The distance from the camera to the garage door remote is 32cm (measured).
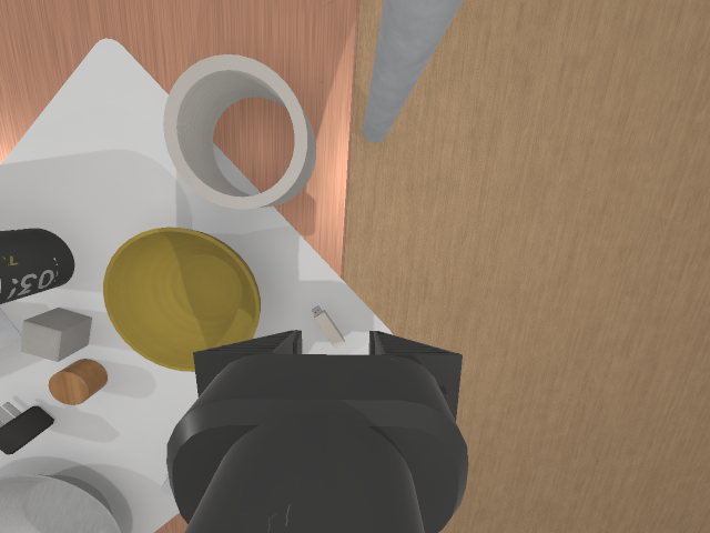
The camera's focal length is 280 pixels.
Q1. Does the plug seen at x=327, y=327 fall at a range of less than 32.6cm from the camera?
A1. yes

